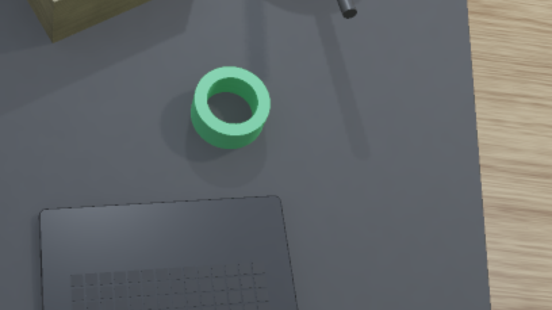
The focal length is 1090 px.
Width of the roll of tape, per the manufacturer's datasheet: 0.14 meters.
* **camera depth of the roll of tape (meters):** 2.11
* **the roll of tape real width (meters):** 0.14
